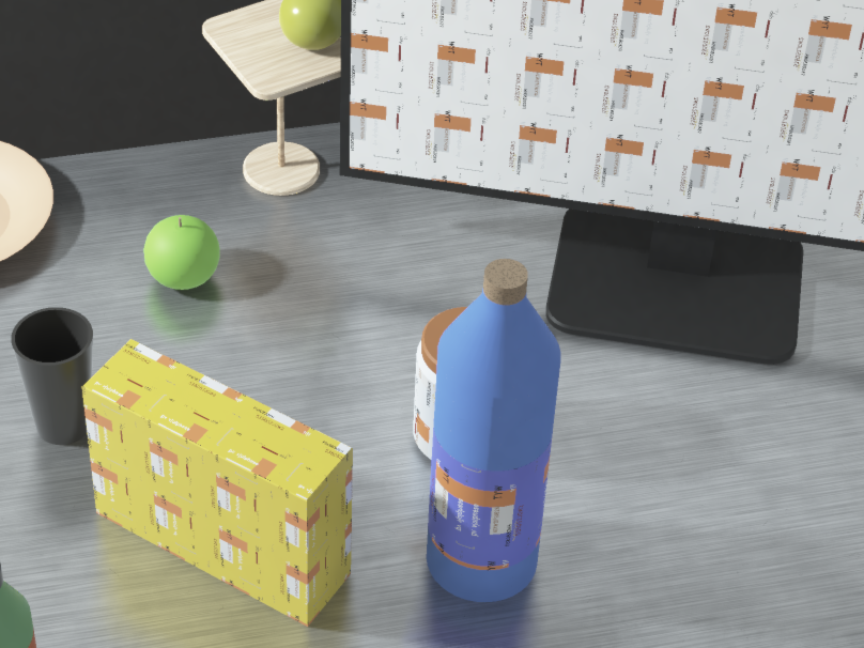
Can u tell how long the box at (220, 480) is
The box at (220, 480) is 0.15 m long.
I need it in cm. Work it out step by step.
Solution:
Real size = 15.0 cm (given)
So the length is 15.0 cm.
